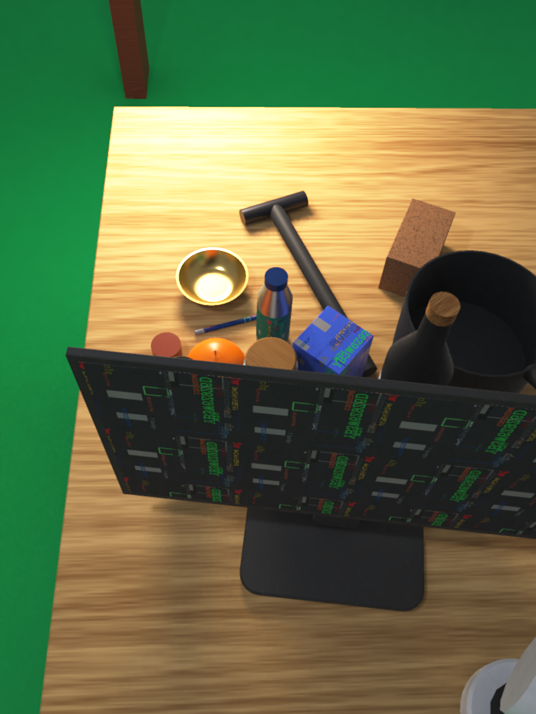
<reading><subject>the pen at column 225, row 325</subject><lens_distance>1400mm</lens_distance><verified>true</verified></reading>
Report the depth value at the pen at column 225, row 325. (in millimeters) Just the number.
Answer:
1400
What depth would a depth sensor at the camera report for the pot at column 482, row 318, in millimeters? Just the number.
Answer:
1432
